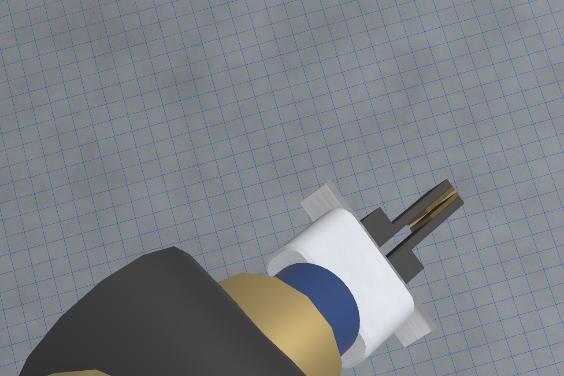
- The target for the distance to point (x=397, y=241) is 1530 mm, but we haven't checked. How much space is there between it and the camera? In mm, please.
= 1355
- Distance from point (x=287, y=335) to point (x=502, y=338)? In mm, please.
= 564
